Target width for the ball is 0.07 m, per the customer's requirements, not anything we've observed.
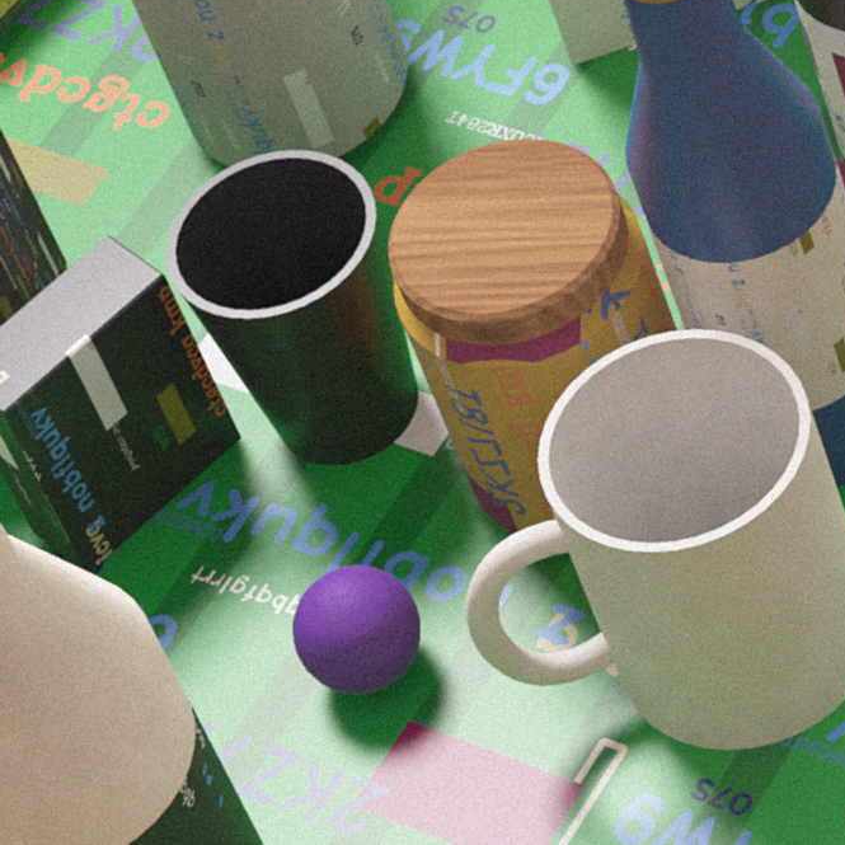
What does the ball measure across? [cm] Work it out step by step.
Distance from the camera ≈ 159.1 cm
Endpoints: (292, 629), (419, 629)
Size in pixels = 419 - 292 = 127 px
Focal length ≈ 5170 px
True size = distance from the camera * size in pixels / focal length = 159.1 * 127 / 5170 = 3.9 cm
